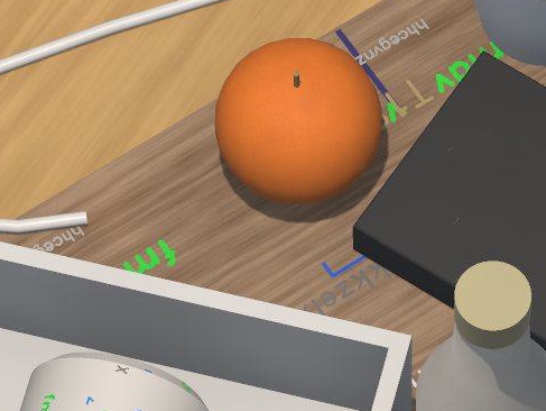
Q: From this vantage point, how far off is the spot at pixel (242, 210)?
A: Roughly 2.17 m.
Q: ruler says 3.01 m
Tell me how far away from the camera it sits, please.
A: 3.01 m.
